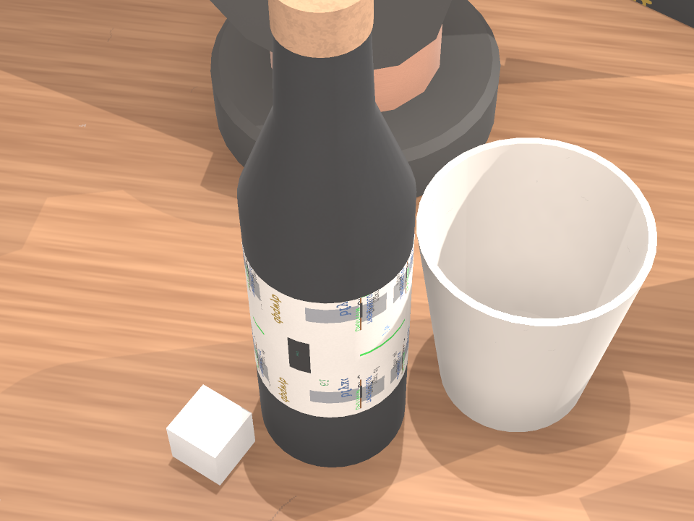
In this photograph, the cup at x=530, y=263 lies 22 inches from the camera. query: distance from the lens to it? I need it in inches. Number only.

22

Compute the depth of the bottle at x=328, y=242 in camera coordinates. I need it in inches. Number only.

16.7

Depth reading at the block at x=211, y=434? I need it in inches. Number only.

20.5

